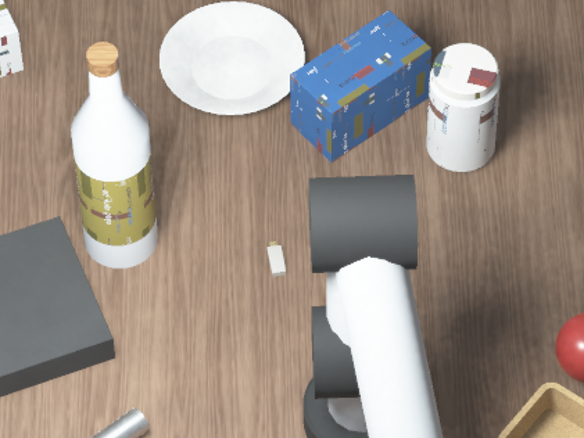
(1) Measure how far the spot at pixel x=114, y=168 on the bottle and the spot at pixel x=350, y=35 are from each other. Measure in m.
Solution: around 0.34 m
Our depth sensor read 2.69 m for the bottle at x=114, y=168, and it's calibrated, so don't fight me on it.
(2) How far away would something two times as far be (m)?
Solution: 5.38 m
